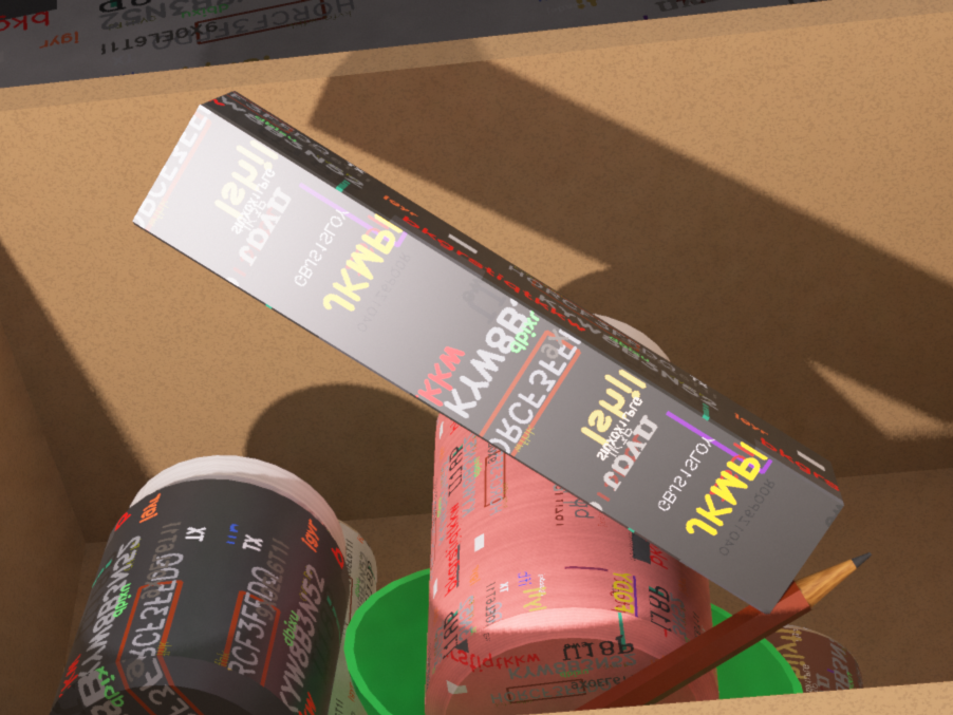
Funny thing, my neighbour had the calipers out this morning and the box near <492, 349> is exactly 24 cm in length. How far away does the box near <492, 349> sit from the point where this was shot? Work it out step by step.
Real size ~ 24.0 cm (your figure)
Edge pixels: (174, 151), (815, 546)
Size in the image = sqrt((815 - 174)**2 + (546 - 151)**2) = 753 px
Focal length ~ 2230 px
Distance from the camera = focal length * real size / size in the image = 2230 * 24.0 / 753 = 71.1 cm
